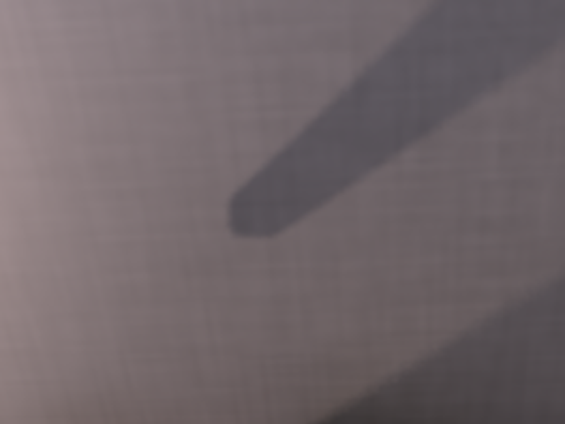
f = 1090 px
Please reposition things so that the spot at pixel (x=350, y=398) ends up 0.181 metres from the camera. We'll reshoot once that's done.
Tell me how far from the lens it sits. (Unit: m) That's 0.136 metres.
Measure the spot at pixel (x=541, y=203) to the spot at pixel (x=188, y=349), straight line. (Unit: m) 0.045 metres
